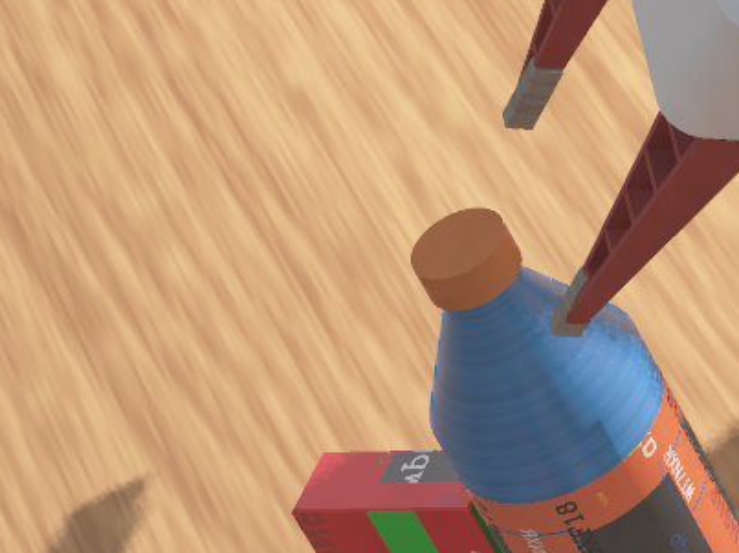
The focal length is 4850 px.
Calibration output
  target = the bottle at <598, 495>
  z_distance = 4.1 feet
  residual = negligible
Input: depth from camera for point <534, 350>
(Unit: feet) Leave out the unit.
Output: 4.1
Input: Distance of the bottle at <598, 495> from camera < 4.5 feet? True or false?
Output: True.
